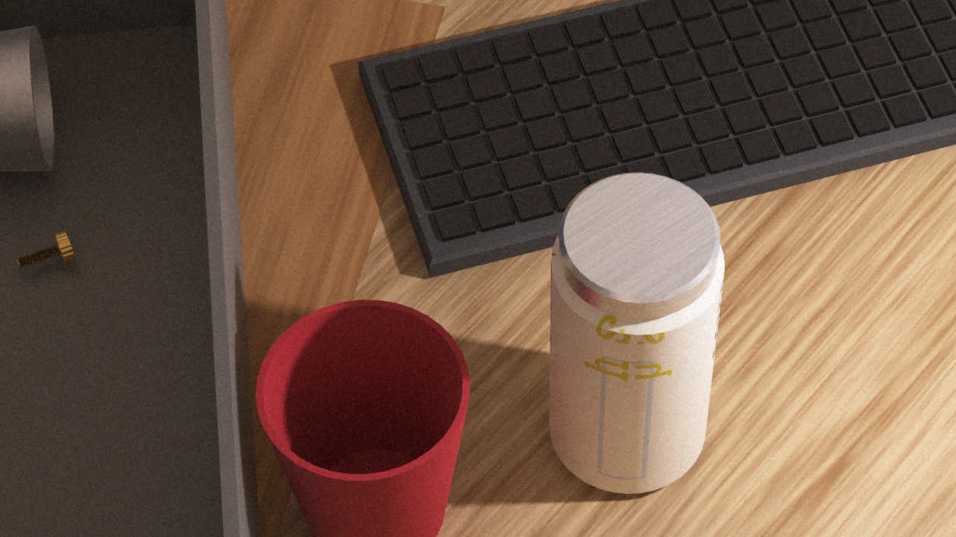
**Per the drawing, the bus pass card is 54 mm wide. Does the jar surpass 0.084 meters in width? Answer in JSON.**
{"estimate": false}

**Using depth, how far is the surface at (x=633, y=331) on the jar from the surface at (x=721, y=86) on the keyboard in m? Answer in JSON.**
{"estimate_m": 0.254}

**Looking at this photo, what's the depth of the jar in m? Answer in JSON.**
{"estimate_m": 0.912}

